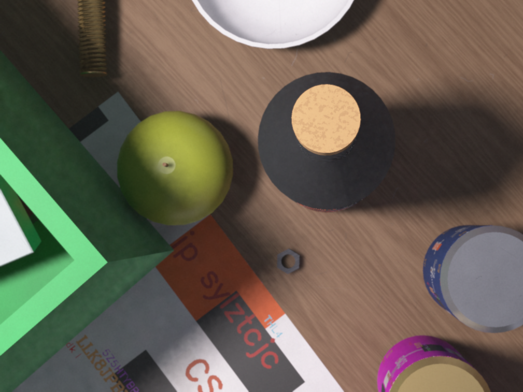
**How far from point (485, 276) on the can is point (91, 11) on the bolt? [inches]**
13.2

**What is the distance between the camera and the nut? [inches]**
28.4

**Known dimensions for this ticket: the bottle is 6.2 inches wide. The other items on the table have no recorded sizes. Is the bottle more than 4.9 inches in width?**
Yes

